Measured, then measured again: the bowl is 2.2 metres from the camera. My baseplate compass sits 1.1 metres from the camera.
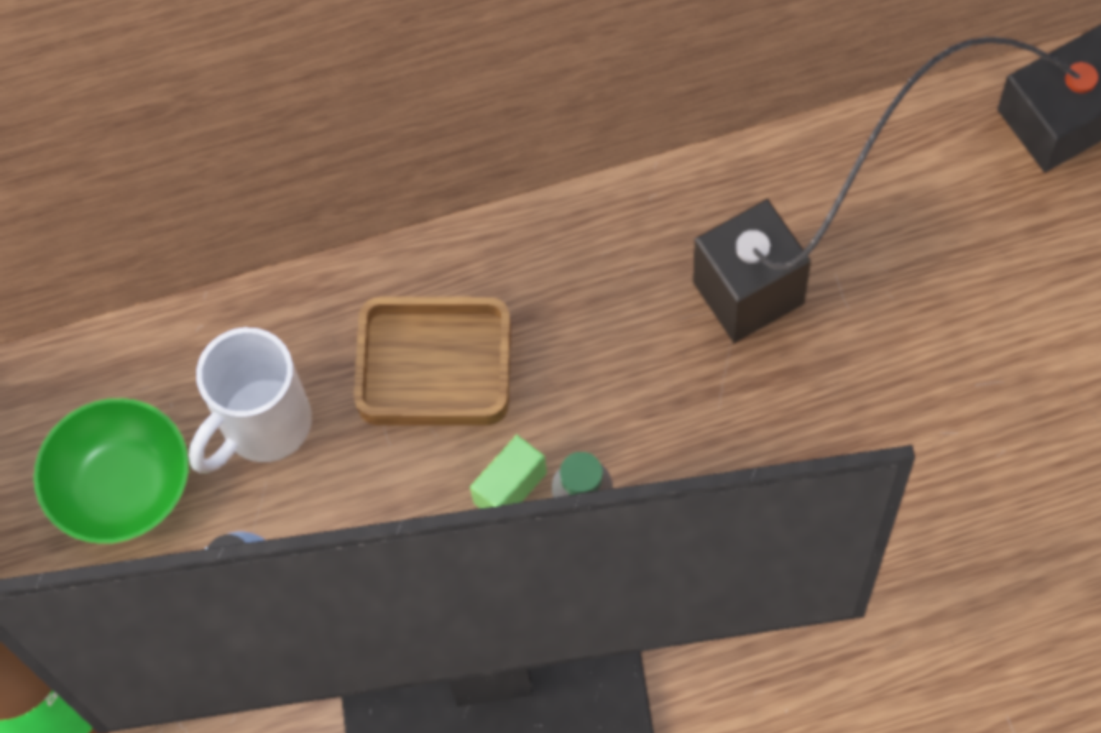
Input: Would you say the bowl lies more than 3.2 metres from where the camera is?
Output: no
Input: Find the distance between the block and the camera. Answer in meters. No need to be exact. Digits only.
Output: 2.1
